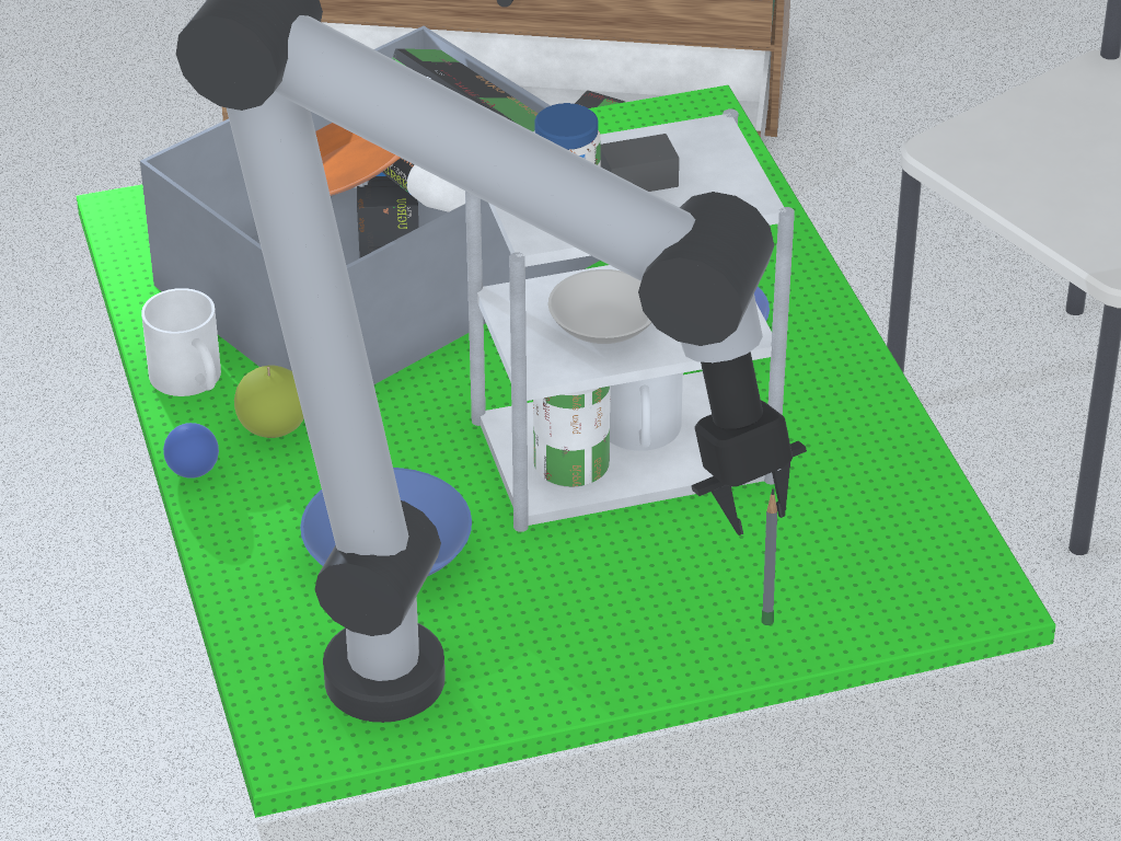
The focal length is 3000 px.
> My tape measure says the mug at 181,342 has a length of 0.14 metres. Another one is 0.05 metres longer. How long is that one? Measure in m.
Going by the figure you gave, it's 0.19 metres.
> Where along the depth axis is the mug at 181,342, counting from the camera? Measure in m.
It's 3.85 metres away.
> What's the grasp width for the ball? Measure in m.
0.07 metres
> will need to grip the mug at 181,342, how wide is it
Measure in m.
0.09 metres wide.
